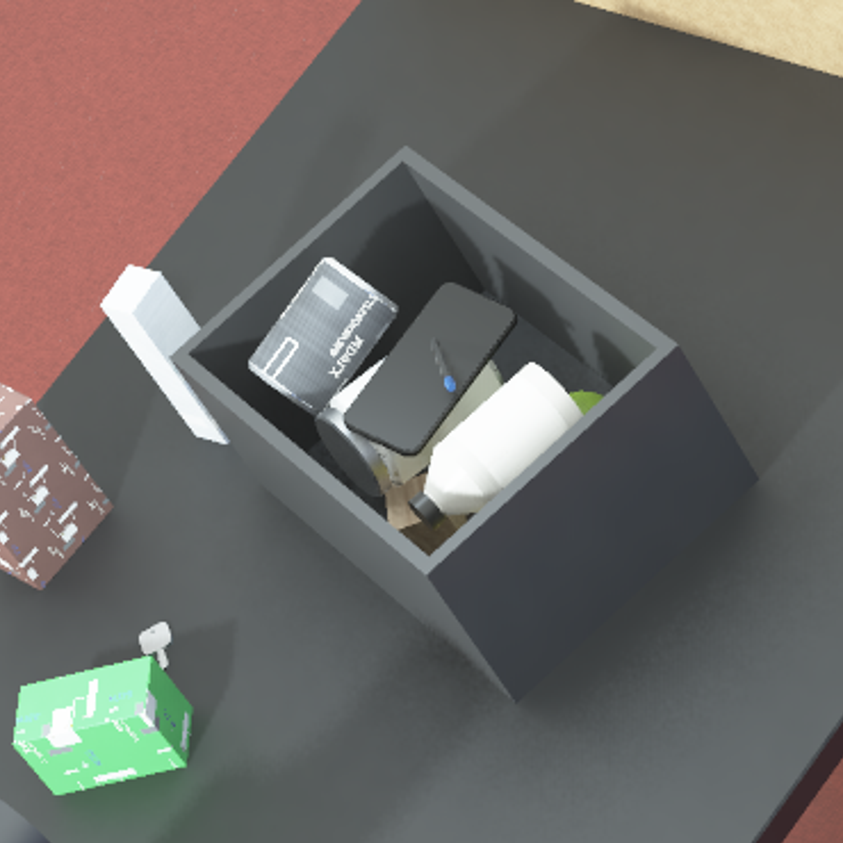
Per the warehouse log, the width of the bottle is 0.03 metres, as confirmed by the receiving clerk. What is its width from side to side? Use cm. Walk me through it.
Actual size = 3.0 cm (as stated)
So the width is 3.0 cm.
